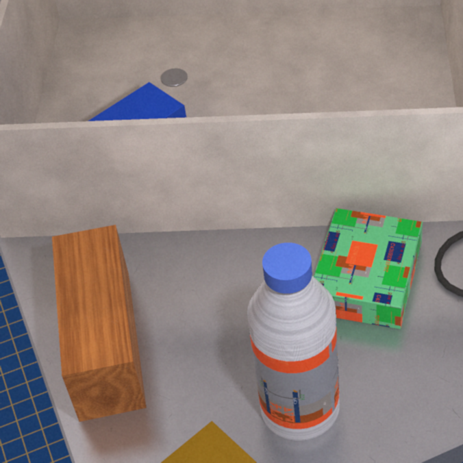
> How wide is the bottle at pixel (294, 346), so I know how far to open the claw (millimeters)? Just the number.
55
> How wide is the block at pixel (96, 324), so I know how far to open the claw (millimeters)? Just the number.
54
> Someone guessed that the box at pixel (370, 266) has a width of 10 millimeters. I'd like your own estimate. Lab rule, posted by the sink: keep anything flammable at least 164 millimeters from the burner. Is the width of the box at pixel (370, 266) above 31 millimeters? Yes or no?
Yes
